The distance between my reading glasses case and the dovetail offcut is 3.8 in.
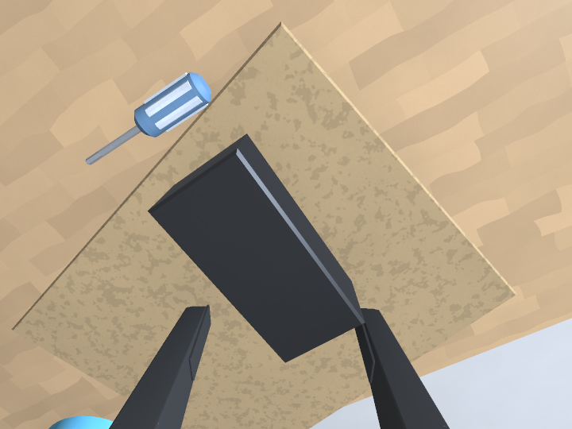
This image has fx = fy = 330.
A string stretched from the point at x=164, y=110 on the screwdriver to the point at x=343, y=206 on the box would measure 4.4 in.
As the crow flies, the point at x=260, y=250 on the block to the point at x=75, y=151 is 6.5 in.
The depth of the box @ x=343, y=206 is 4.4 in.
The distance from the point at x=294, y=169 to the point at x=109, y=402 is 11.3 in.
